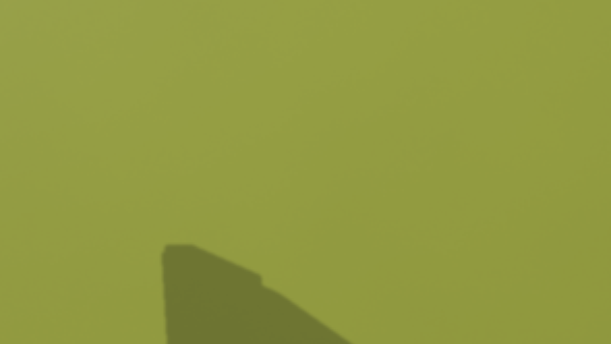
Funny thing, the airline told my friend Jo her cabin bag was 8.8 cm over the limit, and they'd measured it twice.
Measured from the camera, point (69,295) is 17 cm away.
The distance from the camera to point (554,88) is 15 cm.
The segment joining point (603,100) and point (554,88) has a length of 1 cm.
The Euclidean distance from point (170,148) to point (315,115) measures 3 cm.
